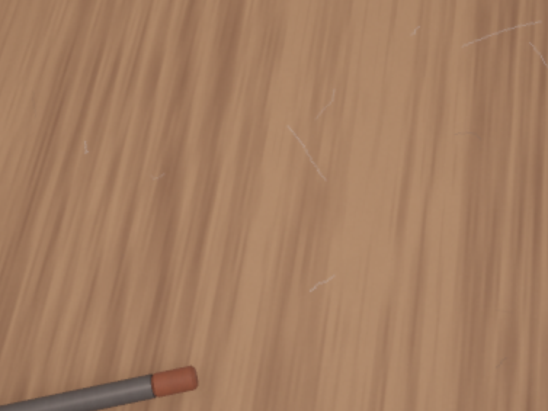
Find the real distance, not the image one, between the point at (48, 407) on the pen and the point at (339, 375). 9.4 cm
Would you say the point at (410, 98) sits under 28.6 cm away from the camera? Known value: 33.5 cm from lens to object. no
